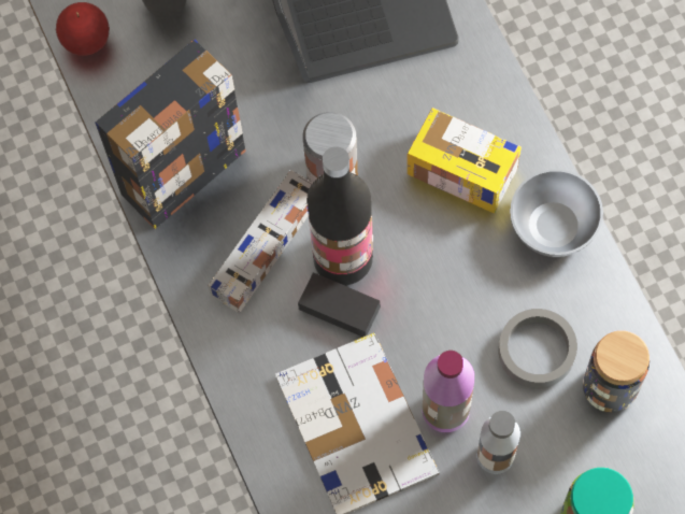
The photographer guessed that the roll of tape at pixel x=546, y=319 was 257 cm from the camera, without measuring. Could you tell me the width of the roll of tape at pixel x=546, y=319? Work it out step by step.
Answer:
Depth ~ 219.9 cm
Opposite edges: (499, 348), (576, 348)
Size in the image = 576 - 499 = 77 px
Focal length ~ 1780 px
Real size = depth * size in the image / focal length = 219.9 * 77 / 1780 = 9.5 cm
